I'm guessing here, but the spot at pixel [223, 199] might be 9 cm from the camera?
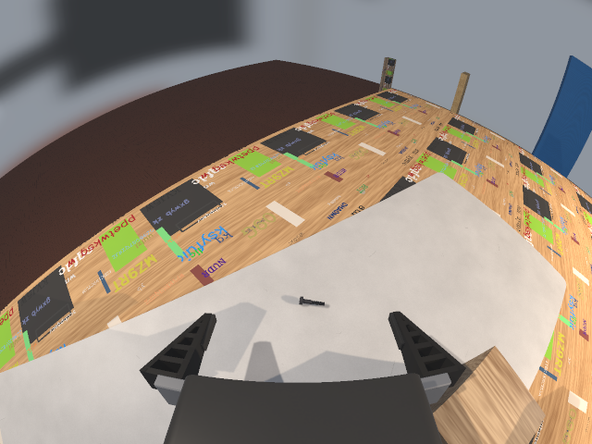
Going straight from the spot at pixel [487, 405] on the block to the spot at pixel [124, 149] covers 292 cm.
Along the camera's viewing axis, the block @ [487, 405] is 8 cm out.
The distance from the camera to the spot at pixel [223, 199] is 24 cm.
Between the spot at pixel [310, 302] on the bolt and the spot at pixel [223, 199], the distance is 13 cm.
